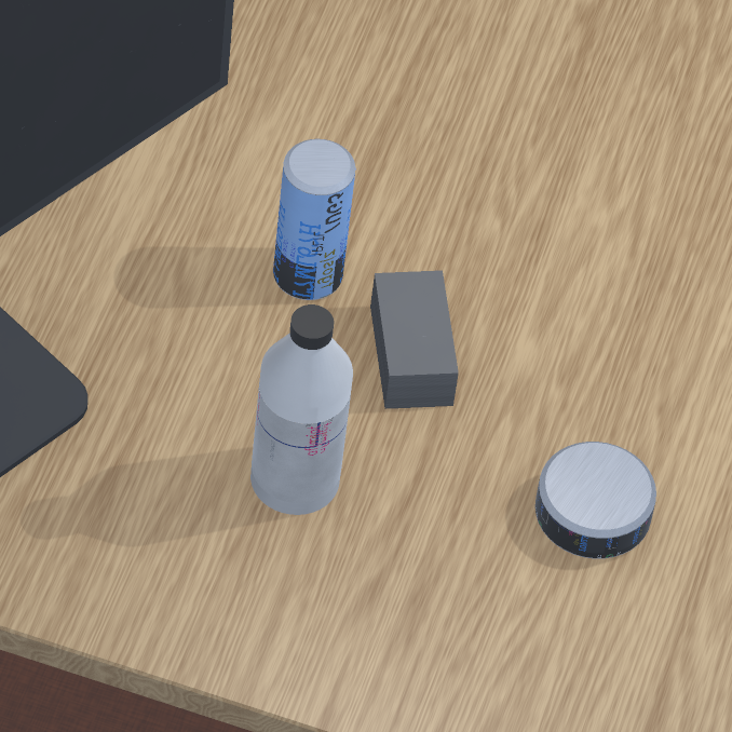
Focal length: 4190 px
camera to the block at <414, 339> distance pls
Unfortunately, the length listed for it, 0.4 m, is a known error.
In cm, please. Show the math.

Real size ≈ 10.4 cm
Edges: (404, 272), (423, 406)
Apparent size = √((423 − 404)² + (406 − 272)²) = 135 px
Distance = focal length × real size / apparent size = 4190 × 10.4 / 135 = 322.8 cm
